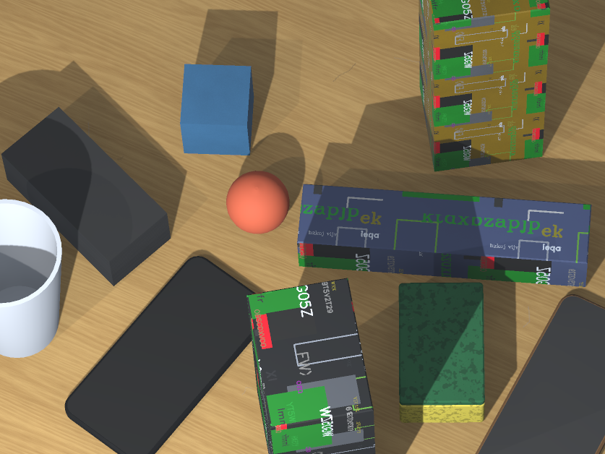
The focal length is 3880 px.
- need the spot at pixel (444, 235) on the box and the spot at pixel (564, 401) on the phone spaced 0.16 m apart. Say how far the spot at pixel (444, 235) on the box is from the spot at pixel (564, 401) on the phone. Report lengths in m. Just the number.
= 0.14
